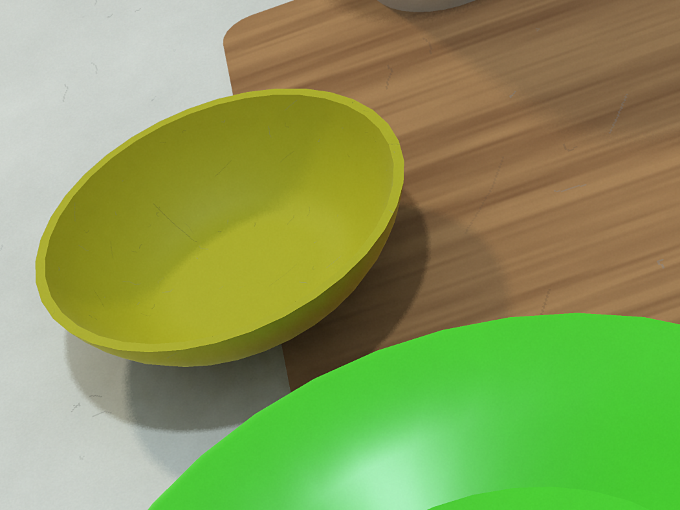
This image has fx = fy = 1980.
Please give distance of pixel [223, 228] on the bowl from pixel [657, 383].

0.166 m.

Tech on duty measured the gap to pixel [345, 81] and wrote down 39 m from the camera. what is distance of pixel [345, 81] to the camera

It looks closer to 0.639 m, so I'd double-check that 39 m.

